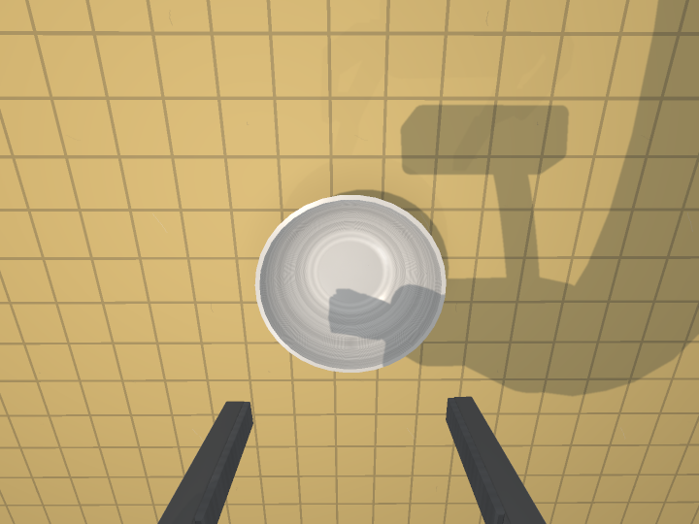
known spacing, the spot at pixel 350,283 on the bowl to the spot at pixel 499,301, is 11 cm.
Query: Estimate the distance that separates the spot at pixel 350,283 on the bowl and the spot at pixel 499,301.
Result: 11 cm.
